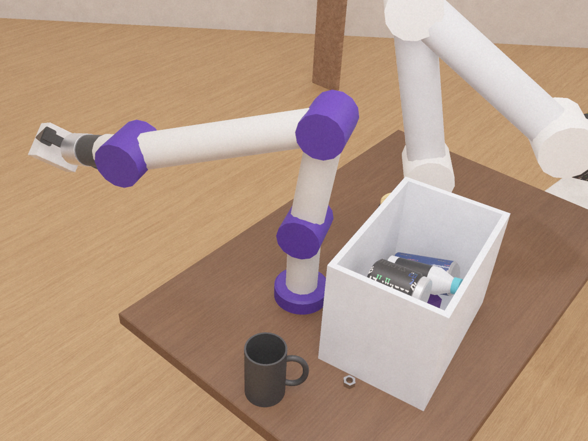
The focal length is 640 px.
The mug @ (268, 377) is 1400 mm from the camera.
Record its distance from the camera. 1400 mm
